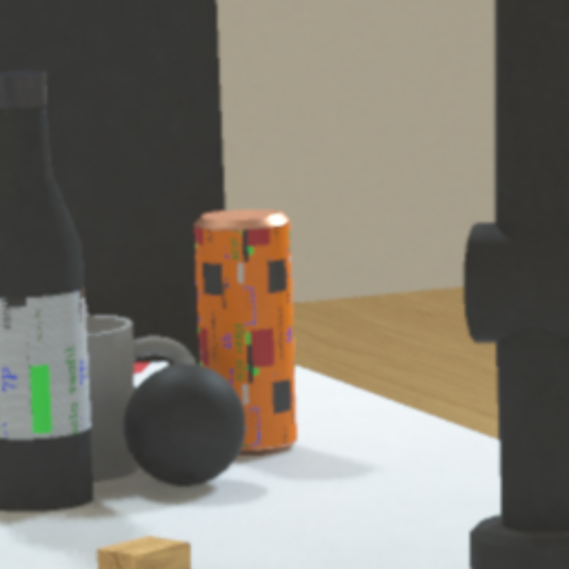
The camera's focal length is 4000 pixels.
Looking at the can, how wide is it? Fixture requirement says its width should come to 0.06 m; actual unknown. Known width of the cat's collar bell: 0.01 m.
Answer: 0.05 m
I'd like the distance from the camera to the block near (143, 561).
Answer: 1.92 m
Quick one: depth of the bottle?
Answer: 2.11 m
